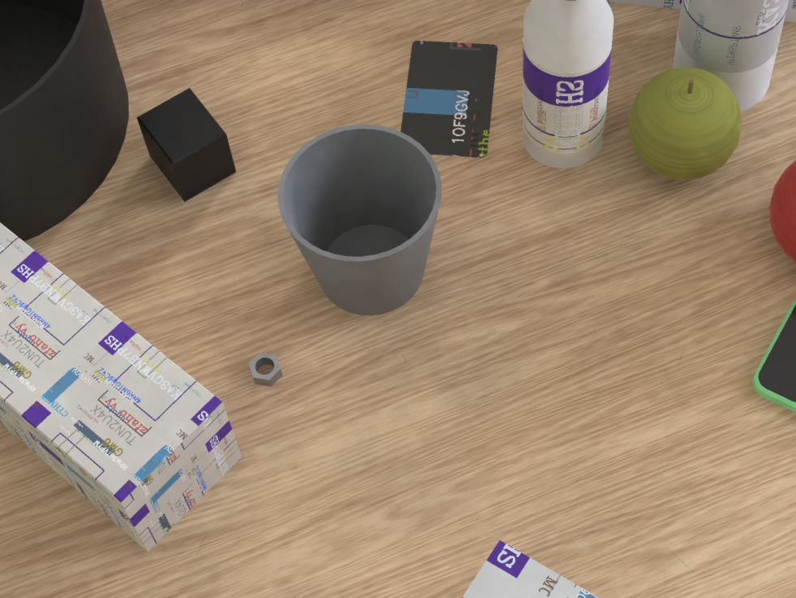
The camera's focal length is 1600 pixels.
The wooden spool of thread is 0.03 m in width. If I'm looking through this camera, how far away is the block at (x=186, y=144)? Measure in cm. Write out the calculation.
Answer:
Physical span: about 4.5 cm
Edges: (155, 162), (219, 125)
Apparent span = sqrt((219 - 155)^2 + (162 - 125)^2) = 74 px
Distance from the camera = focal length * physical span / apparent span = 1600 * 4.5 / 74 = 97.3 cm
